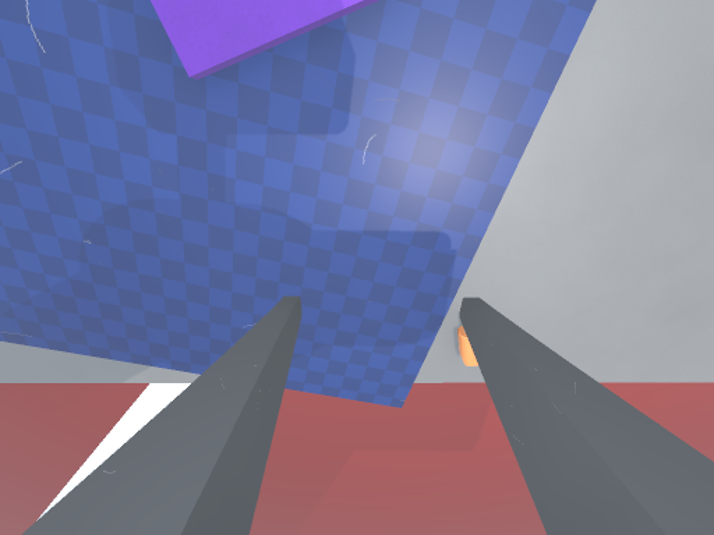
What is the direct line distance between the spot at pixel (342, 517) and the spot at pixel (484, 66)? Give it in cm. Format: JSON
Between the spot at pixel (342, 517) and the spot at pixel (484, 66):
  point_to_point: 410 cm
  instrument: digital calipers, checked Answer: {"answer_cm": 410}
